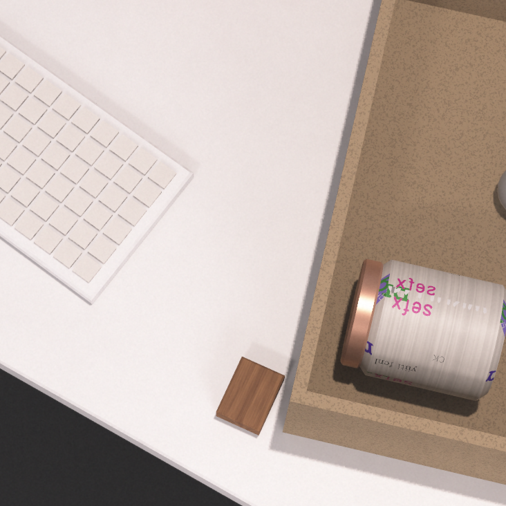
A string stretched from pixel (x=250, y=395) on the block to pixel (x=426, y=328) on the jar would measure 14.7 cm.
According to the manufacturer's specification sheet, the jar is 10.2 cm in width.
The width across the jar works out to 10.2 cm.
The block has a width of 3.3 cm.
